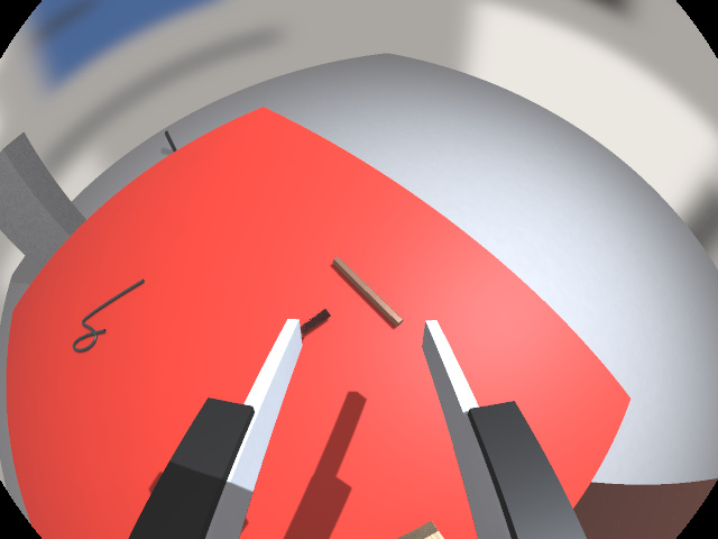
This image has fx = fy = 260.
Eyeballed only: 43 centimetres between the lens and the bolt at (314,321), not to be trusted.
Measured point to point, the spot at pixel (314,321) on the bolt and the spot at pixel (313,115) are 269 centimetres apart.
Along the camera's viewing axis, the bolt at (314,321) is 19 centimetres out.
